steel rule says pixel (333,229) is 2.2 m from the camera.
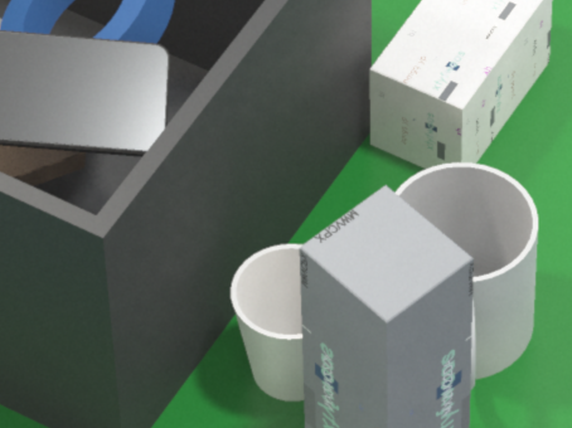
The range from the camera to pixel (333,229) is 2.2 m.
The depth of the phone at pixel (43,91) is 2.3 m.
